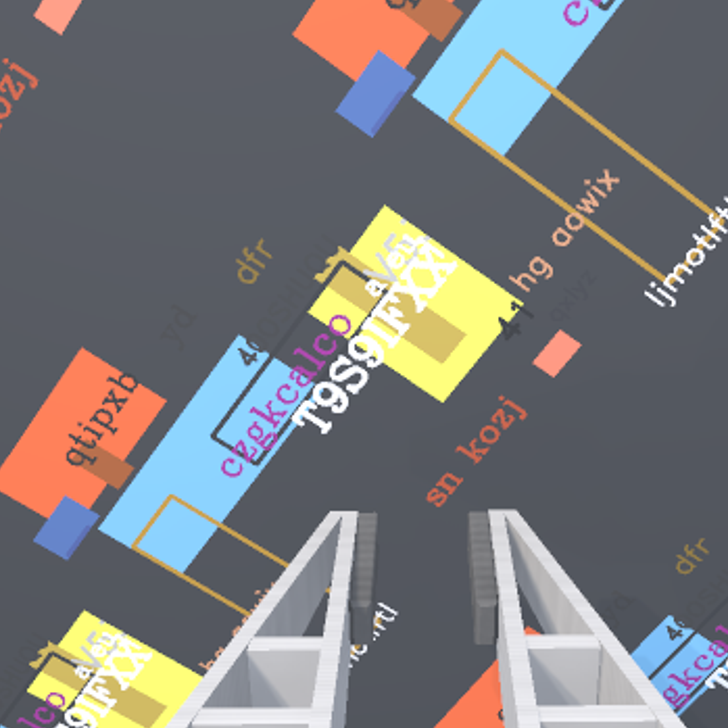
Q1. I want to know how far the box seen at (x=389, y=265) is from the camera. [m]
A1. 0.128

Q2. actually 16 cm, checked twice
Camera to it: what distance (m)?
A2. 0.16

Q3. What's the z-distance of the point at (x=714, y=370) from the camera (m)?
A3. 0.165

